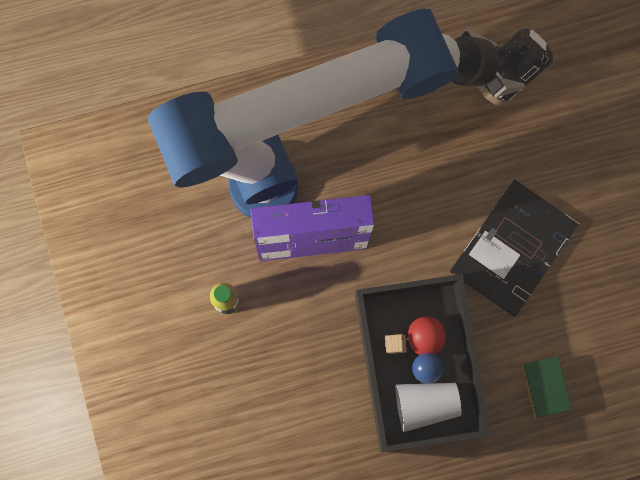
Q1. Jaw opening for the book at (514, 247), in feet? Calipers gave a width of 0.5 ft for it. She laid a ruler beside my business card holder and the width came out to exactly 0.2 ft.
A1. 0.5 ft

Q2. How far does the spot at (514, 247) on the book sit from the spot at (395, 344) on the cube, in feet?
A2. ~1 ft

